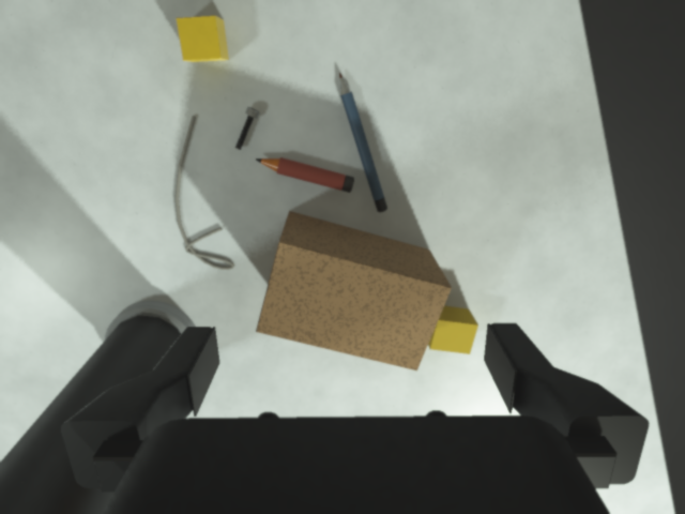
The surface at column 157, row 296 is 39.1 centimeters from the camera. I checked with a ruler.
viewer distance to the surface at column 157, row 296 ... 39.1 centimeters
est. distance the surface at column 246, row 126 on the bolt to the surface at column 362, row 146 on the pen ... 8.5 centimeters
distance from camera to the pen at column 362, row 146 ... 34.2 centimeters
